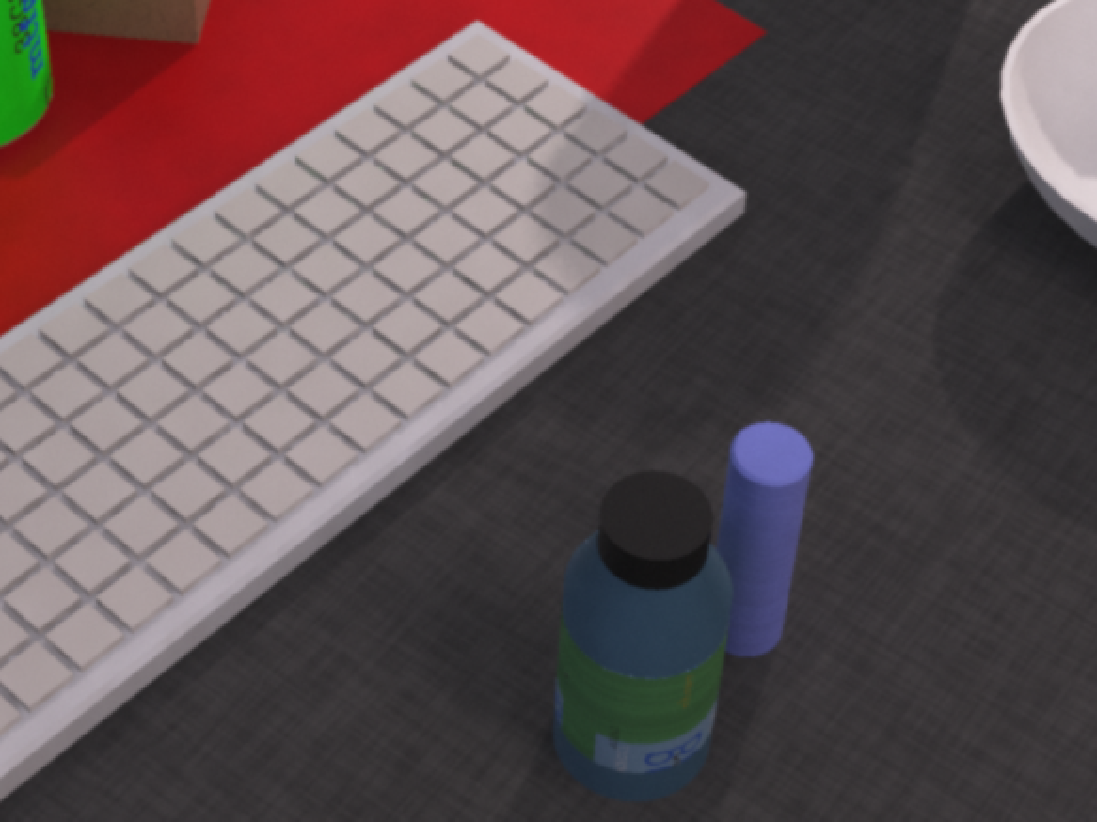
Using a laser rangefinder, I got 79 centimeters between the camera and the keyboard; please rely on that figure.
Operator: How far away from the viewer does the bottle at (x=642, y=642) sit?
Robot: 67.7 centimeters
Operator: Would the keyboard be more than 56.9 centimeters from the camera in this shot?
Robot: Yes
